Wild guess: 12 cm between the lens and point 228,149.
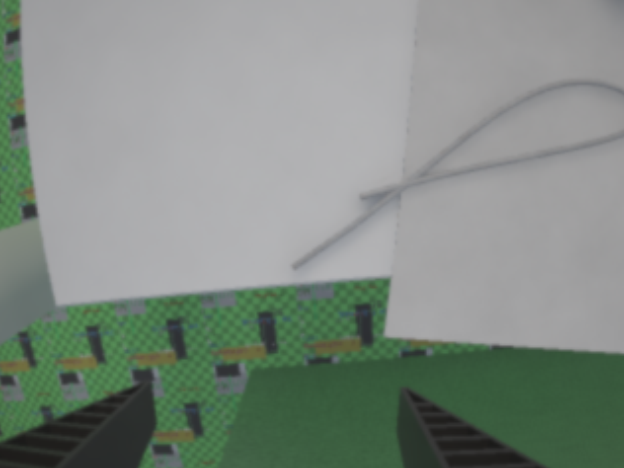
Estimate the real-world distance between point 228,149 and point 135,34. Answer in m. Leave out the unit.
0.085
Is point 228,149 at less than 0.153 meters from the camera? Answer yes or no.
no
